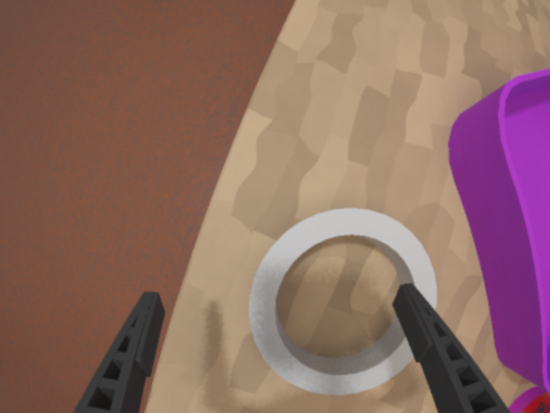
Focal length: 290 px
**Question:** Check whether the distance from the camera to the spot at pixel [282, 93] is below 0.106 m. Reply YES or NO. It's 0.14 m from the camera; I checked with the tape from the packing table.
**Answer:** NO.

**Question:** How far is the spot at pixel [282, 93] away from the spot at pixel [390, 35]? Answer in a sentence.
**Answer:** It comes to 0.077 m.

